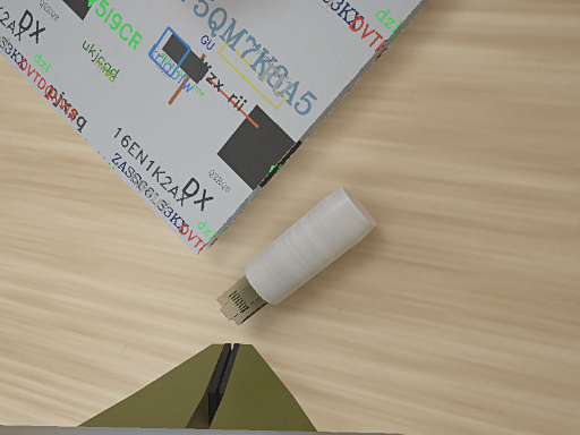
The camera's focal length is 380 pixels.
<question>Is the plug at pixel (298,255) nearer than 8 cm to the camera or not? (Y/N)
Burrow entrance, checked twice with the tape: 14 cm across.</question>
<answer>N</answer>
